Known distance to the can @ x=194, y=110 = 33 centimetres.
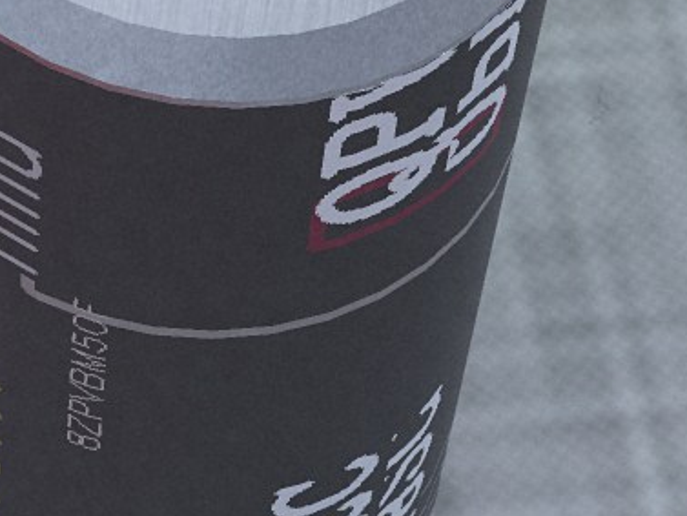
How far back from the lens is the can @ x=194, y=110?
33 centimetres
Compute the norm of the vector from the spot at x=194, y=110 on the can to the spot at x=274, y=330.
3.9 centimetres
